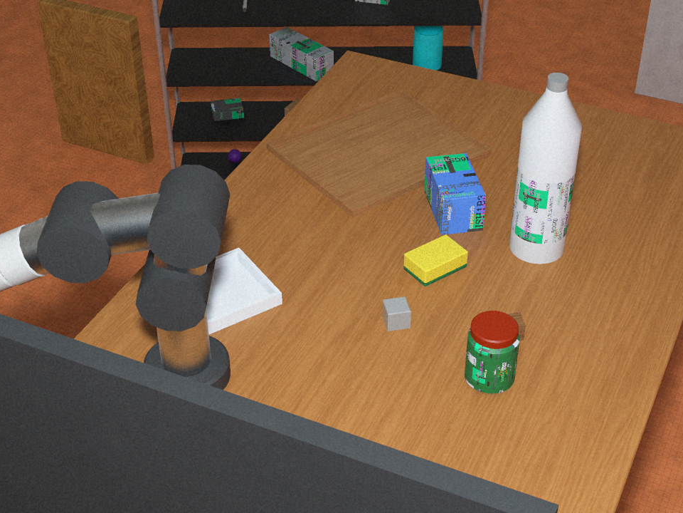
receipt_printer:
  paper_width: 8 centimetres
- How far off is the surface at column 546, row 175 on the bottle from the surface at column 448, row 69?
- It comes to 167 centimetres.
